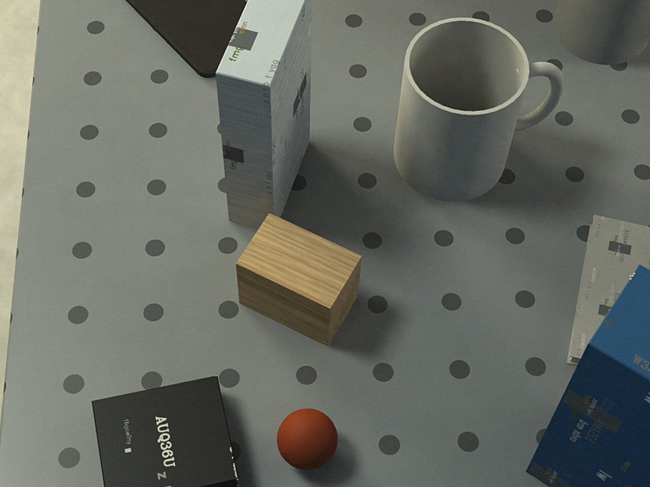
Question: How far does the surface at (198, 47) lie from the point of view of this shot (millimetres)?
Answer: 952 mm.

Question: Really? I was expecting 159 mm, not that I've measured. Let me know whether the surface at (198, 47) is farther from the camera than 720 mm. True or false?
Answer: True.

